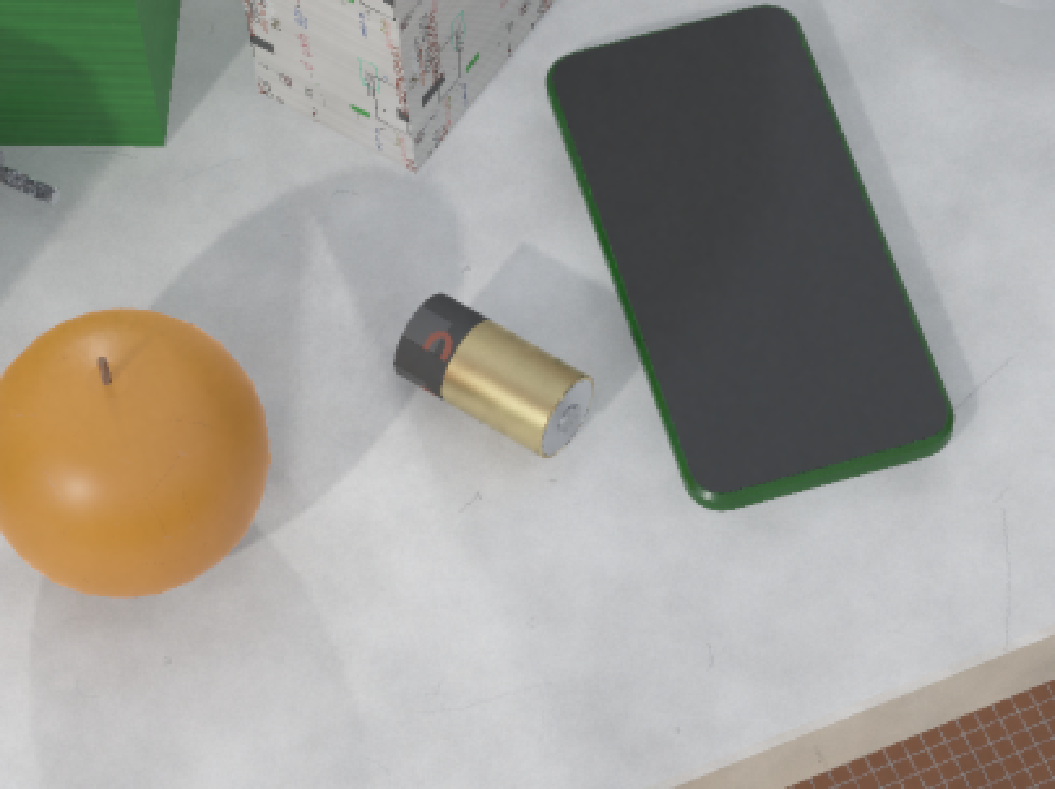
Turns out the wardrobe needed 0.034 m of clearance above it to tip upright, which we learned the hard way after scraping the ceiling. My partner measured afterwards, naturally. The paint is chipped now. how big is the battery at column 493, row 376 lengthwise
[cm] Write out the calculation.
Depth ≈ 121.8 cm
Edge pixels: (406, 325), (578, 423)
Size in the image = √((578 − 406)² + (423 − 325)²) = 198 px
Focal length ≈ 4440 px
Real size = depth × size in the image / focal length = 121.8 × 198 / 4440 = 5.4 cm
